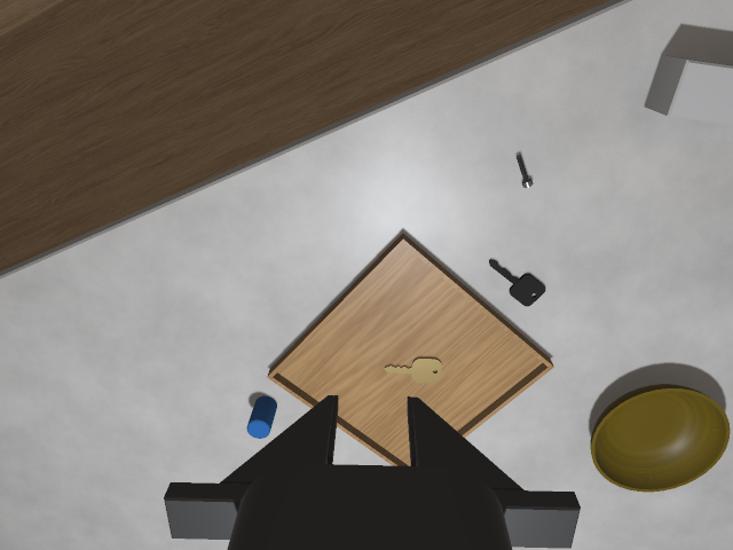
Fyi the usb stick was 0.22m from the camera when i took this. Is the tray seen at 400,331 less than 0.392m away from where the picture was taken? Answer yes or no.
No.
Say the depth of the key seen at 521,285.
0.452m.
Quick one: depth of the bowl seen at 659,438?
0.512m.
